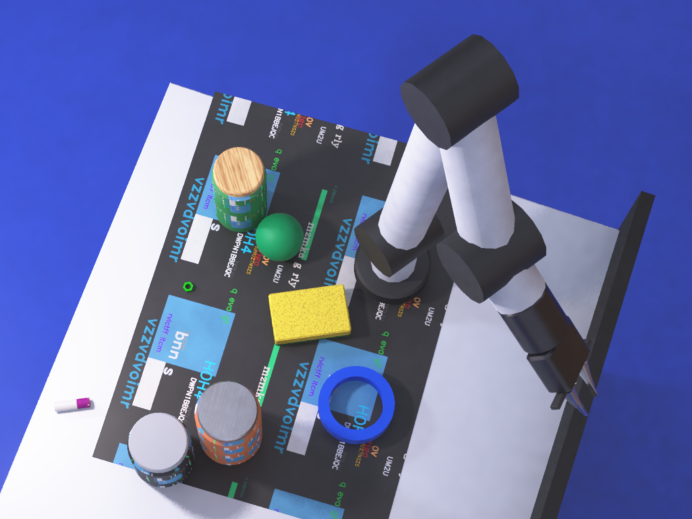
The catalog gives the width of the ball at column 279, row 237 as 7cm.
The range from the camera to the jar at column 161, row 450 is 220cm.
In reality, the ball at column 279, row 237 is 7cm wide.
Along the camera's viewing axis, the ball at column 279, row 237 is 234cm out.
